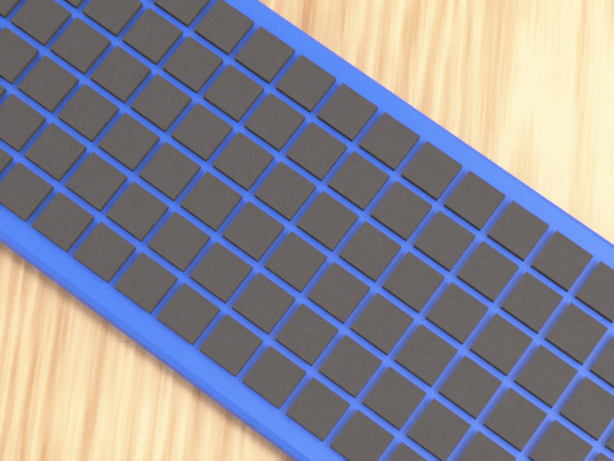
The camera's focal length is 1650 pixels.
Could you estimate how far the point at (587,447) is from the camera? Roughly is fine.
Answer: 57 centimetres
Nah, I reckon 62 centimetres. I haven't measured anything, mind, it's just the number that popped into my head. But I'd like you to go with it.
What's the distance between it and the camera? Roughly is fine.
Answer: 57 centimetres
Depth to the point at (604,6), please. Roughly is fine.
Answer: 63 centimetres
